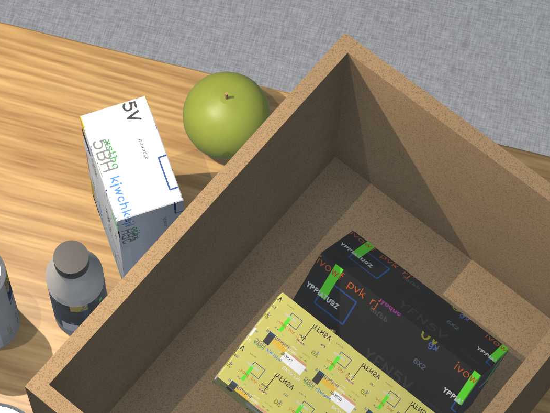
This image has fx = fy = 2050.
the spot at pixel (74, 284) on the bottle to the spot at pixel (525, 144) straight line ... 1.09 meters.
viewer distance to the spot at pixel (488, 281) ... 1.87 meters.
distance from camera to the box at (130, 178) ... 1.71 meters.
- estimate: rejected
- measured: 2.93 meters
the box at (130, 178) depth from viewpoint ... 2.93 meters.
